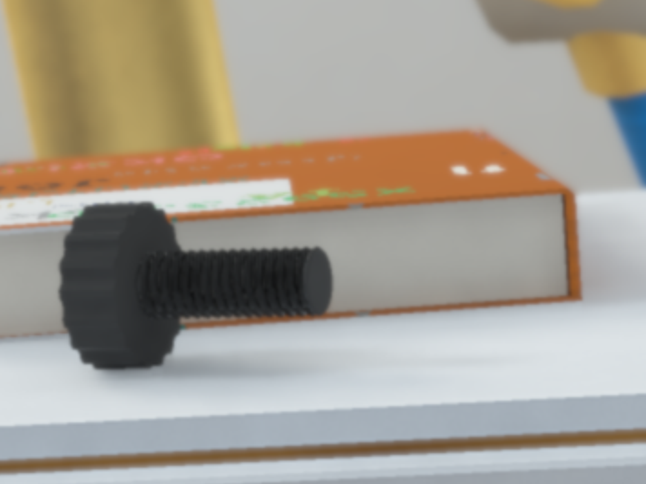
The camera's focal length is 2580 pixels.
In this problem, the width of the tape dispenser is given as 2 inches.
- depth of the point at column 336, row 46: 169 inches
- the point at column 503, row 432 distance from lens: 15 inches
